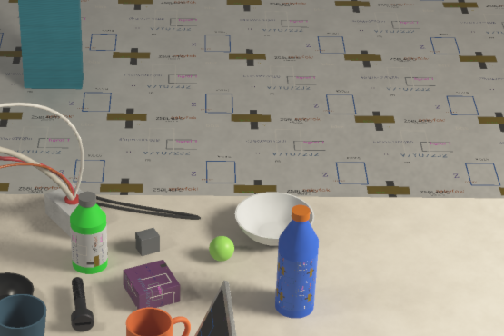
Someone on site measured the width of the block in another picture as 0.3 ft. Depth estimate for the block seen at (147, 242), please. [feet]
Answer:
8.1 ft
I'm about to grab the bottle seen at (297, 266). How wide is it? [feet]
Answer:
0.2 ft
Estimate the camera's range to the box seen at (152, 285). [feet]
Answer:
7.8 ft
